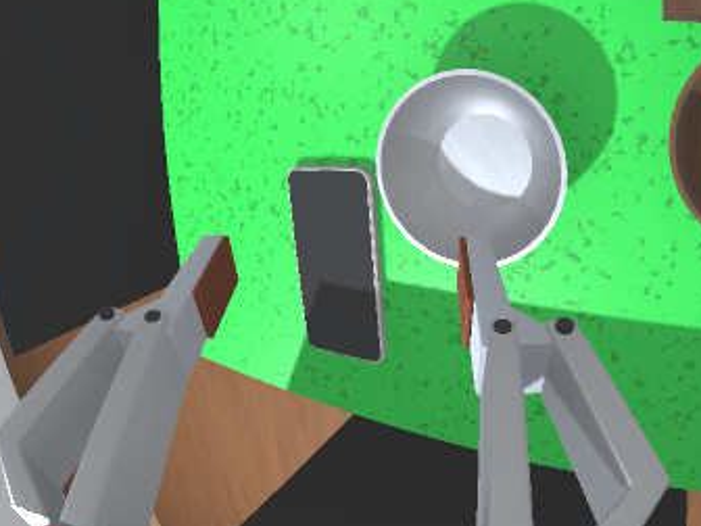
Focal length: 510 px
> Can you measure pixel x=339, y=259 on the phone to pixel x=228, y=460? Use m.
roughly 1.943 metres
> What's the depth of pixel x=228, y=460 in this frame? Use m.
roughly 2.032 metres
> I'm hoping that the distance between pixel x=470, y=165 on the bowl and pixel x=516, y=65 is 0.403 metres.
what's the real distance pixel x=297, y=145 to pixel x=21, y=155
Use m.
roughly 0.374 metres
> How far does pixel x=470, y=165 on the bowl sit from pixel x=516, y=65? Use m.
roughly 0.066 metres
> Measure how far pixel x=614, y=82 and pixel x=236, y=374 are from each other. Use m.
roughly 1.697 metres
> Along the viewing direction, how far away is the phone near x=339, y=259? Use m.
roughly 0.365 metres
